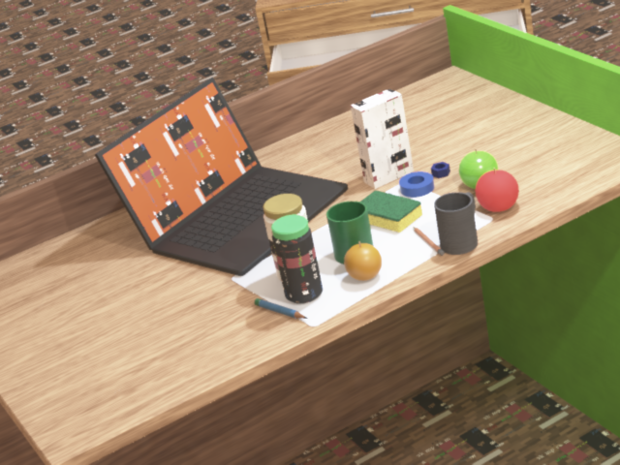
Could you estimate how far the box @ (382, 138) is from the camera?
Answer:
2.48 meters
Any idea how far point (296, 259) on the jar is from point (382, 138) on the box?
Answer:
0.42 meters
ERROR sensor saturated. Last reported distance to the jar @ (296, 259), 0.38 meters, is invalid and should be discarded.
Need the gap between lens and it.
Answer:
2.17 meters
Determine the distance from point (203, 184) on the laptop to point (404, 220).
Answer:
0.43 meters
